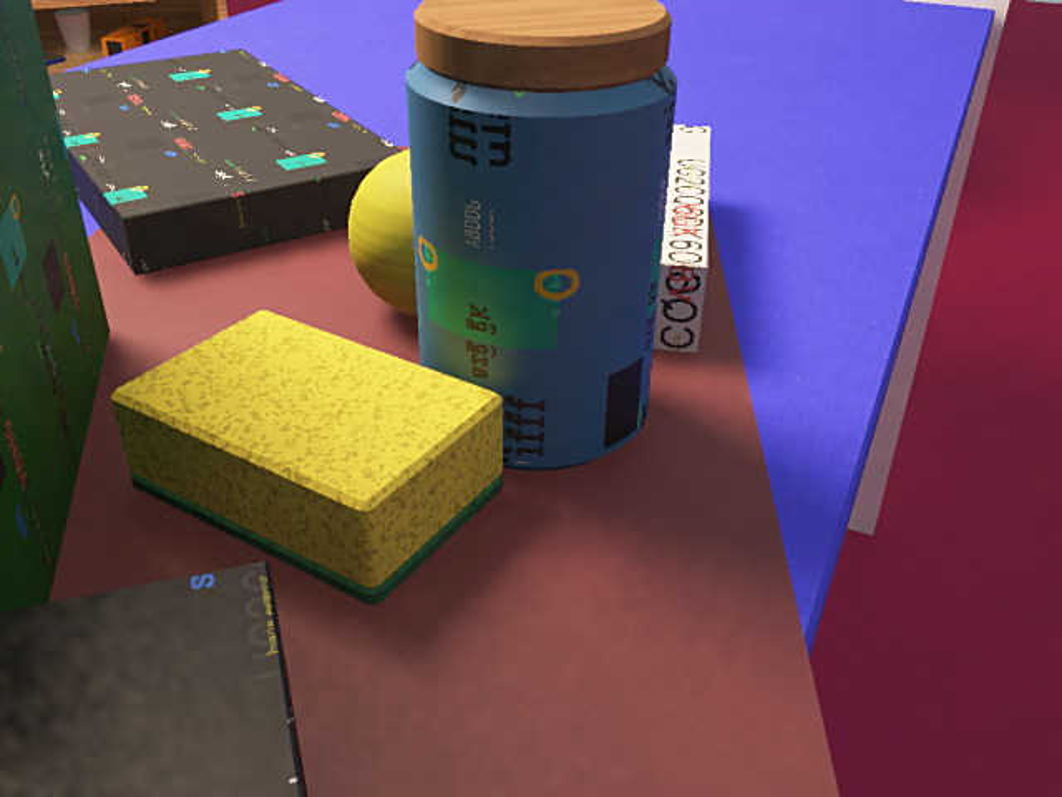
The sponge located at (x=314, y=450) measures 0.076 m across.
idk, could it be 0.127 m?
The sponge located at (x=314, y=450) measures 0.076 m across.
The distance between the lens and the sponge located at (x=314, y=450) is 0.295 m.
